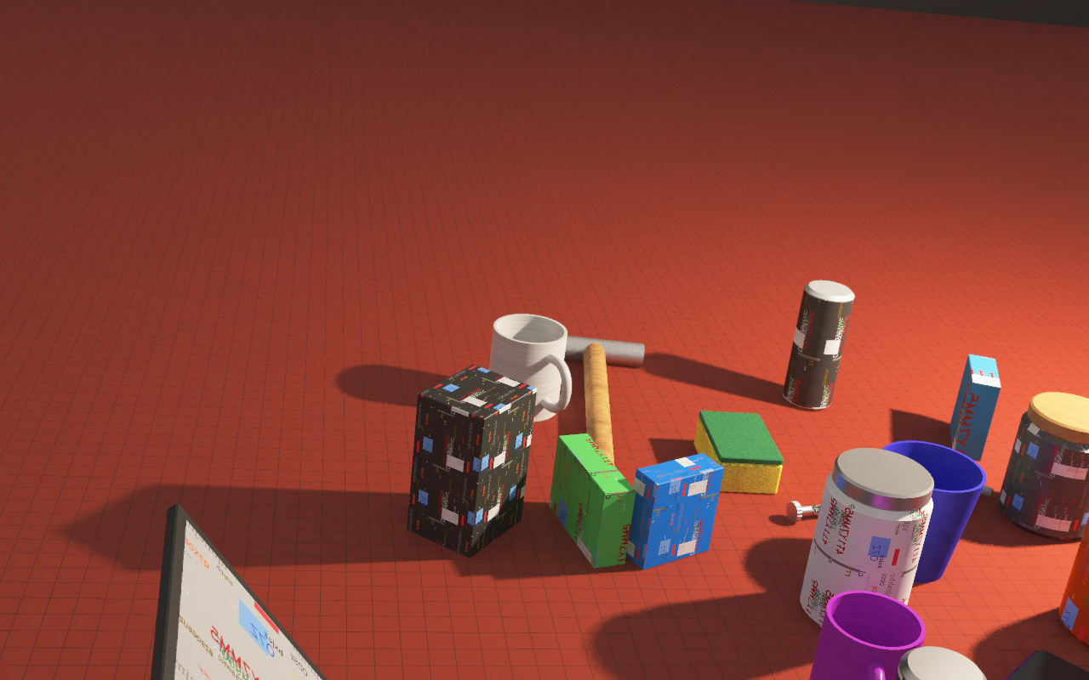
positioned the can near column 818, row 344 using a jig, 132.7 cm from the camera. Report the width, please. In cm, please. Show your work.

Depth = 132.7 cm (as stated)
Endpoints: (793, 340), (842, 350)
Span in the image = sqrt((842 - 793)**2 + (350 - 340)**2) = 50 px
Focal length ~ 1320 px
Real span = depth * span in the image / focal length = 132.7 * 50 / 1320 = 5.0 cm
